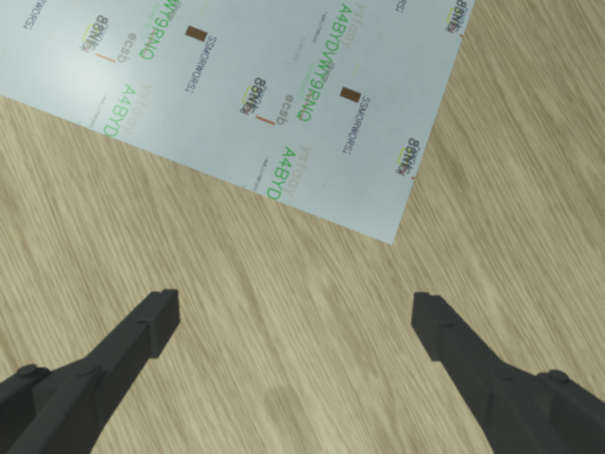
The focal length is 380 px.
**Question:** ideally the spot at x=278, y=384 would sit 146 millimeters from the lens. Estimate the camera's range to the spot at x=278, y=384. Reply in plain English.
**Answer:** 227 millimeters or so.

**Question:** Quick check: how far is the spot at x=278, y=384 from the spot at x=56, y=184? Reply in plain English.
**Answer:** It's about 180 millimeters.

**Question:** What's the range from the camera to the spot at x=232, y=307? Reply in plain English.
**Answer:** I'd say 230 millimeters.

